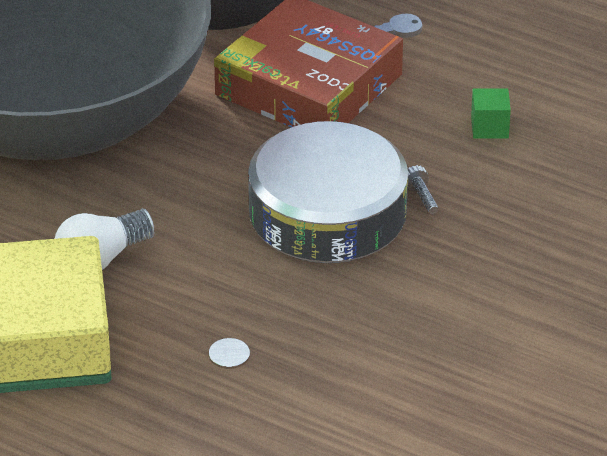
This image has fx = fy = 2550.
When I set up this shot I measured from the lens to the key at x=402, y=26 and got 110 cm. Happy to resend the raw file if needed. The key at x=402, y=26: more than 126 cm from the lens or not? No.
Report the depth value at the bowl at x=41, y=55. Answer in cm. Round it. 108 cm from the camera.
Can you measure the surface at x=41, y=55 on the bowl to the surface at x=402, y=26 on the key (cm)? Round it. 16 cm
